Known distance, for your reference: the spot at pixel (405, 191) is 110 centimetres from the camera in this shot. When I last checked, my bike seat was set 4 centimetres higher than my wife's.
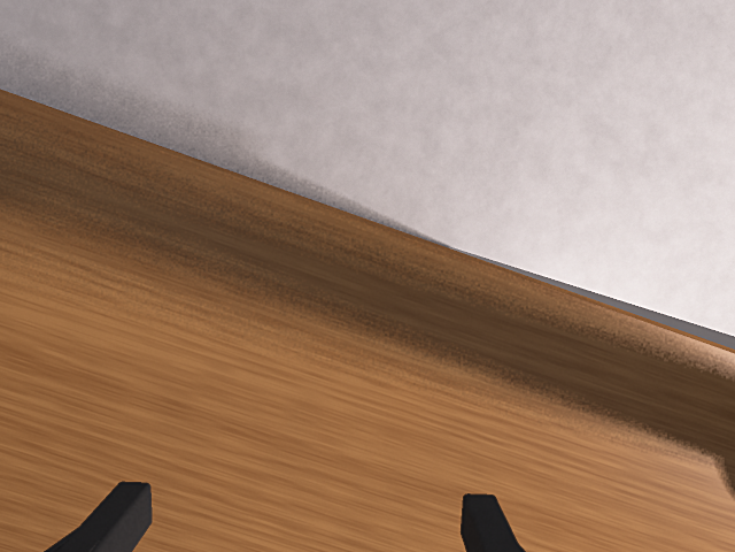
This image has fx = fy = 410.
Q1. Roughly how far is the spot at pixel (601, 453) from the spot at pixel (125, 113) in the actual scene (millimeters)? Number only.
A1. 1238

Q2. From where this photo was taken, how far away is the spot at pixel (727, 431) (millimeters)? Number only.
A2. 216

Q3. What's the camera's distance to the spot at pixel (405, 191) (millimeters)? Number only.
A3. 1100

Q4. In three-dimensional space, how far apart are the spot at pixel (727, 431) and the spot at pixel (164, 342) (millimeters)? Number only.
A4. 291

